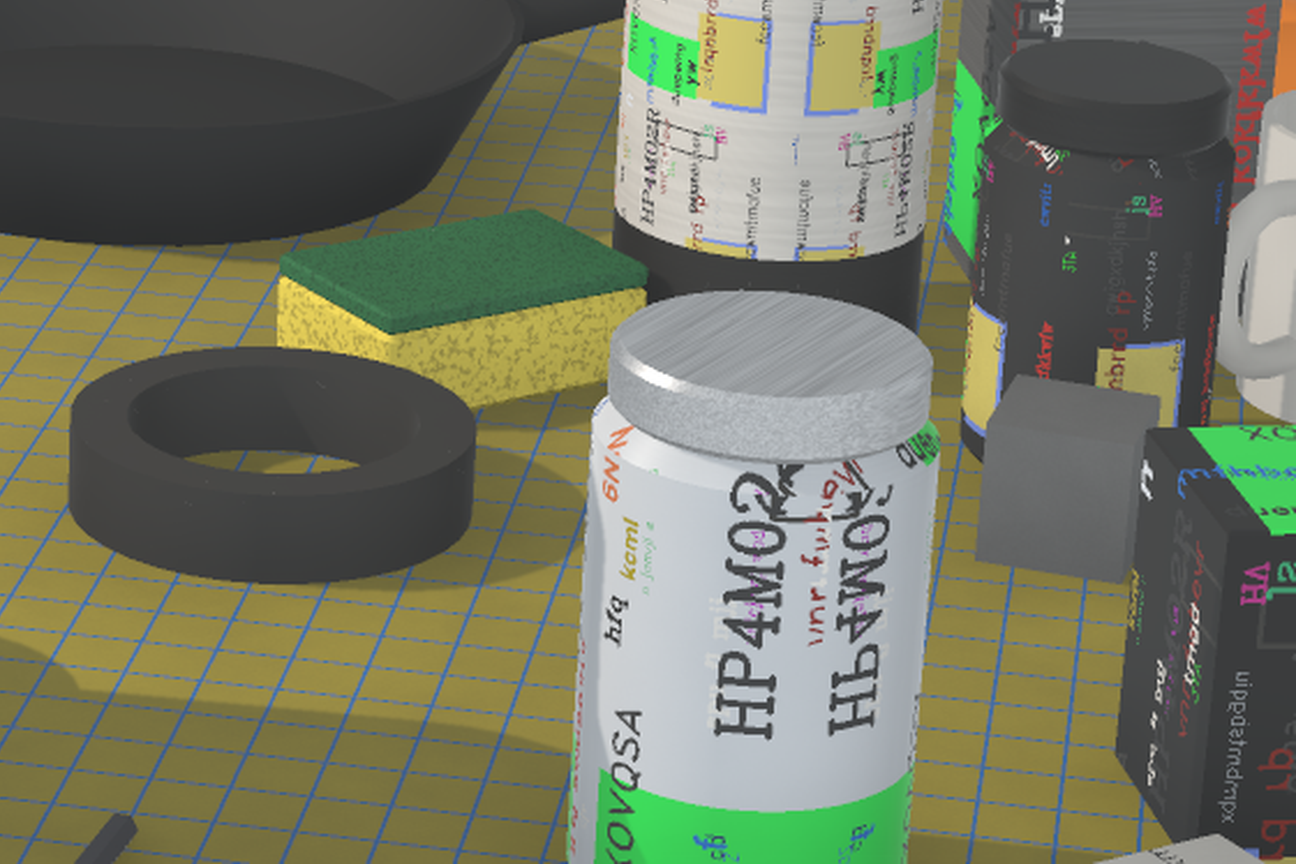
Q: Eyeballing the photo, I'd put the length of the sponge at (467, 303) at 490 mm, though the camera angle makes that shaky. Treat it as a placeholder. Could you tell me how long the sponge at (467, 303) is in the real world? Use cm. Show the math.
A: Distance ≈ 141.2 cm
Opposite edges: (292, 346), (645, 283)
Span in pixels = √((645 - 292)² + (346 - 283)²) = 359 px
Focal length ≈ 5110 px
Physical span = distance · span in pixels / focal length = 141.2 · 359 / 5110 = 9.9 cm
